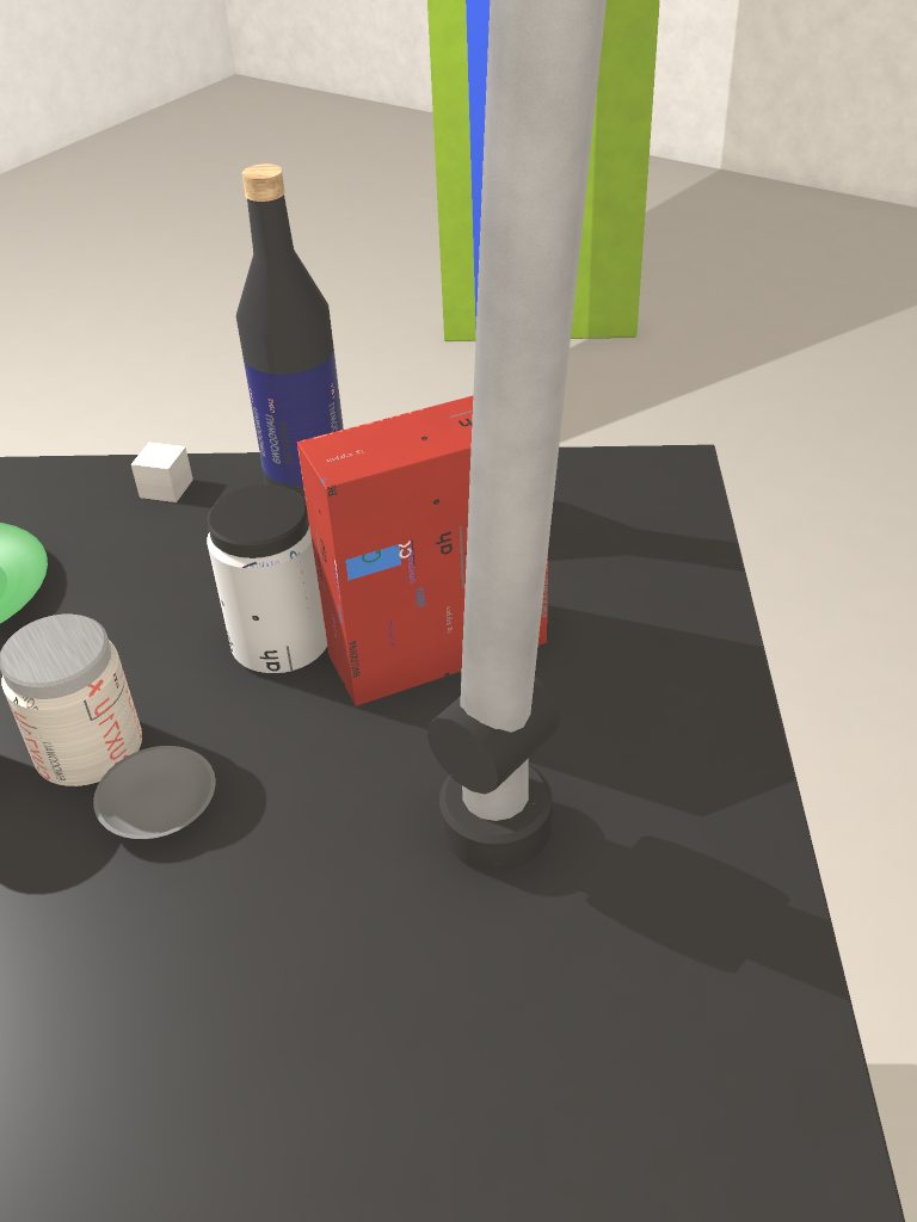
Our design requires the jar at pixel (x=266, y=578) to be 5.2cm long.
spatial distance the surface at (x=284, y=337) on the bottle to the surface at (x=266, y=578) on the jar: 21.7cm
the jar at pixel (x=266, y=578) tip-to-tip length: 14.3cm
